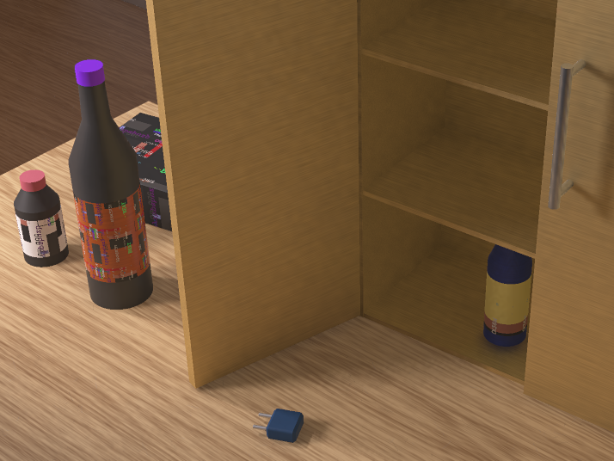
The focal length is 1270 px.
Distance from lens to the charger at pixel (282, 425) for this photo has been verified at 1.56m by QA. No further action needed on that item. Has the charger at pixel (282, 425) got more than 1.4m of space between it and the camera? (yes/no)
yes
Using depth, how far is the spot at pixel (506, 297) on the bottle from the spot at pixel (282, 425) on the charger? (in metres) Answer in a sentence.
The distance from the spot at pixel (506, 297) on the bottle to the spot at pixel (282, 425) on the charger is 0.34m.
